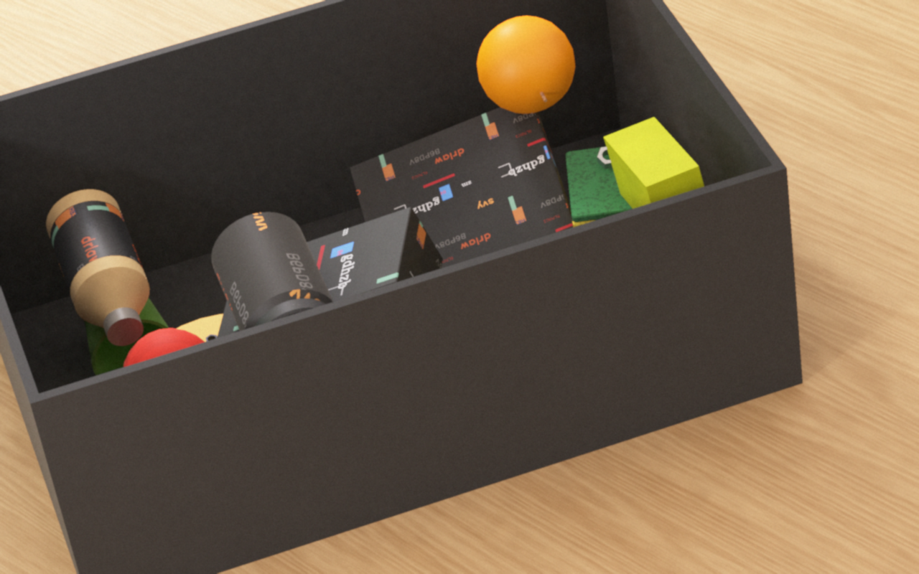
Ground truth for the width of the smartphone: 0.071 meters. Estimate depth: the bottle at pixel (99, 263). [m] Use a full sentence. The z-distance from the camera to the bottle at pixel (99, 263) is 2.49 meters.
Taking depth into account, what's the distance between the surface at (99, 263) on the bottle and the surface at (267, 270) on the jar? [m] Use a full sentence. The 3D distance between the surface at (99, 263) on the bottle and the surface at (267, 270) on the jar comes to 0.21 meters.
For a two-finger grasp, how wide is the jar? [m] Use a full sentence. Measured across, the jar comes to 0.07 meters.
